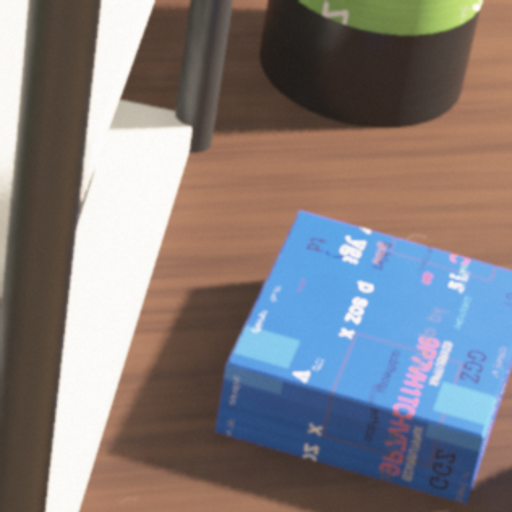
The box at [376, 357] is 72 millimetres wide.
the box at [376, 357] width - 72 millimetres
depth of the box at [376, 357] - 663 millimetres
